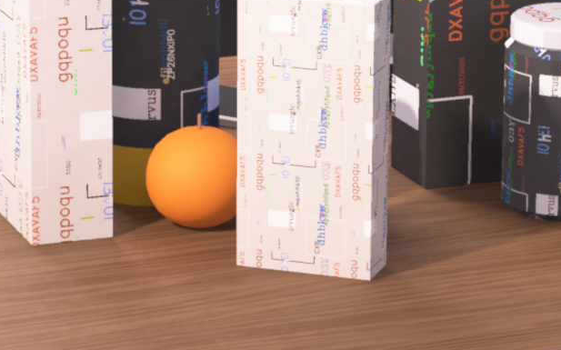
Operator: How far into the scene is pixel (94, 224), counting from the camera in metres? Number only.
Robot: 2.26
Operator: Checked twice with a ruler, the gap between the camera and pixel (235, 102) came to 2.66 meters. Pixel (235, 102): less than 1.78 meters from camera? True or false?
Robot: False
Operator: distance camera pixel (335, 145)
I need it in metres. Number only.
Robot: 2.26
